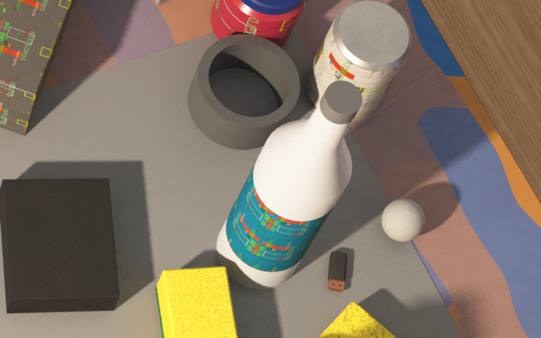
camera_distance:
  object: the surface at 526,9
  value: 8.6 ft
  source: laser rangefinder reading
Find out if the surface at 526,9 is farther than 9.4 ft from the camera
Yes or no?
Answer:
no
